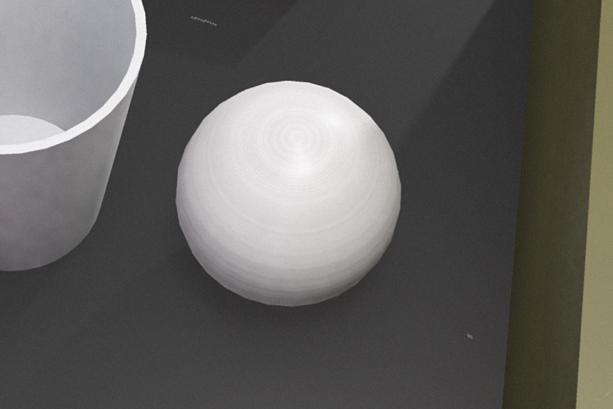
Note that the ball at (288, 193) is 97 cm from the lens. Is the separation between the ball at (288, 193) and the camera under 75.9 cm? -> no
